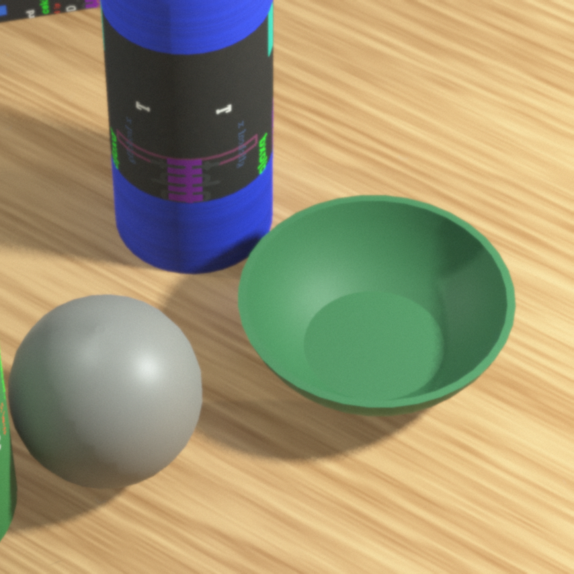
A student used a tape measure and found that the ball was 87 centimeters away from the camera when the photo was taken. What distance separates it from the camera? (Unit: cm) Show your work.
Depth ~ 87.0 cm (from the question)
So the depth is 87.0 cm.
